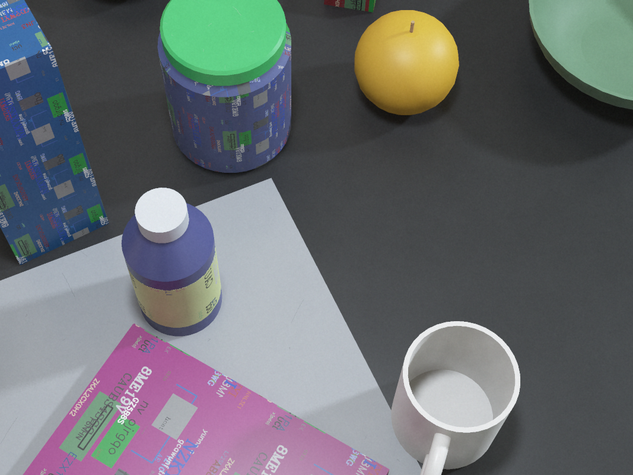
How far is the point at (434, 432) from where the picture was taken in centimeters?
Roughly 58 centimetres

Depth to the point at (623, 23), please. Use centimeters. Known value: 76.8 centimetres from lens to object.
76.8 centimetres

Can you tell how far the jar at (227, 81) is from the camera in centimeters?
Roughly 60.8 centimetres

